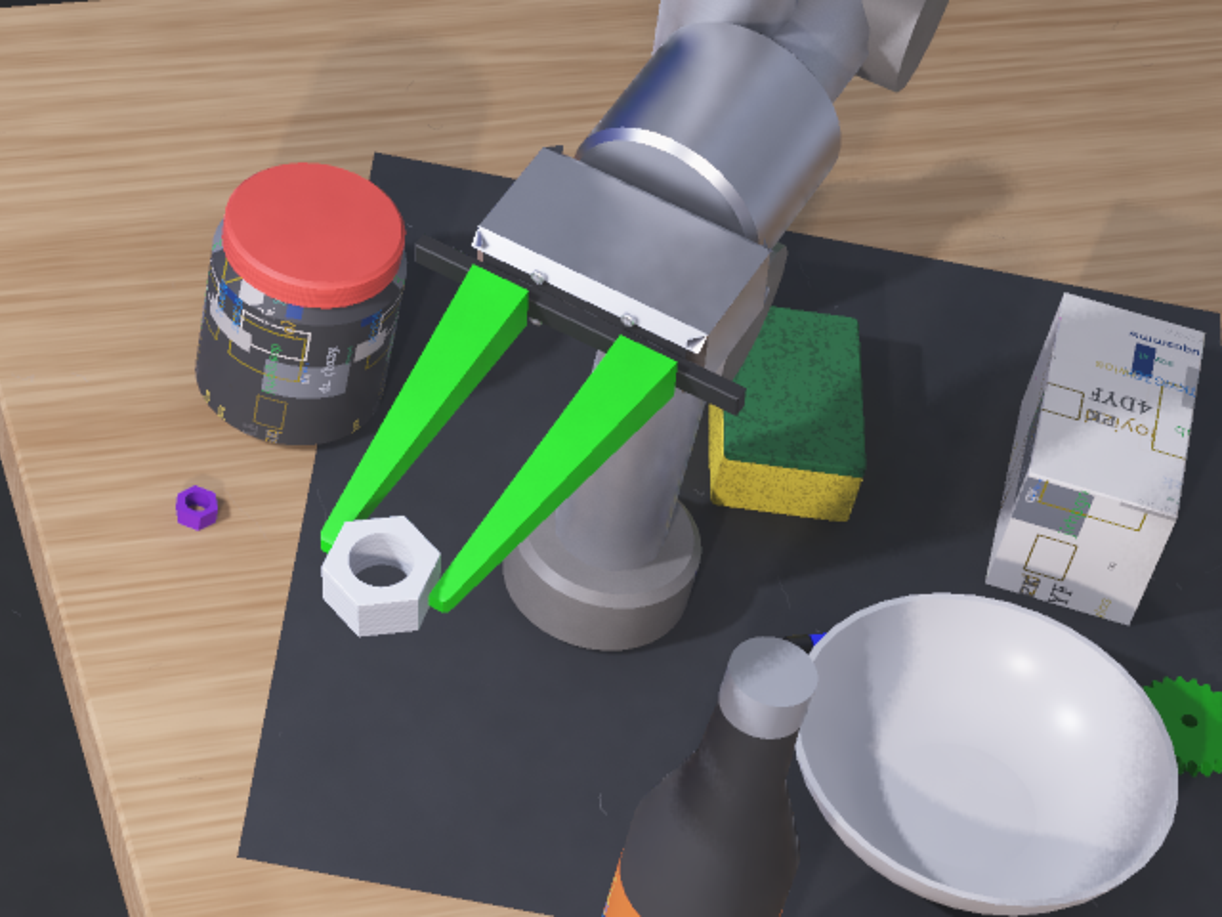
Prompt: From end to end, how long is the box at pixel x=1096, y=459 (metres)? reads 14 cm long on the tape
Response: 0.14

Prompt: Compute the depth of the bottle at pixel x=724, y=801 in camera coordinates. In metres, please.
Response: 1.254

